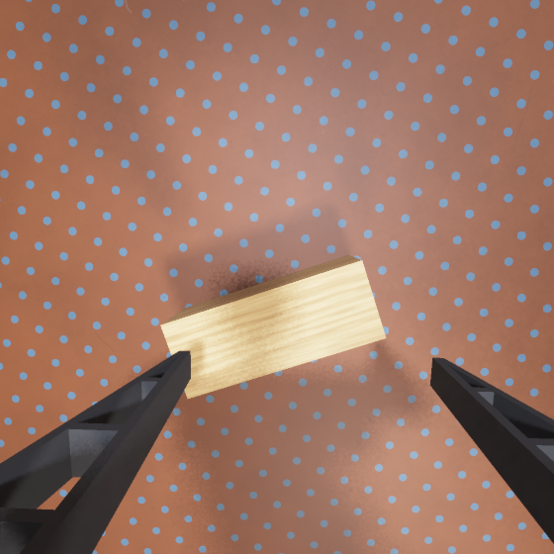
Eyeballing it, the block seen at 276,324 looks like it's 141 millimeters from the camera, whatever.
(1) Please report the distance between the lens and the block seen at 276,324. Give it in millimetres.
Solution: 207
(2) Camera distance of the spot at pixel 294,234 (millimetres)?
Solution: 247
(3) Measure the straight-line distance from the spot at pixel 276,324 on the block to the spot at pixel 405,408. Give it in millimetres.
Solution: 117
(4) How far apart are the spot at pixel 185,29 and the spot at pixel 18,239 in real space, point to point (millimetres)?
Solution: 171
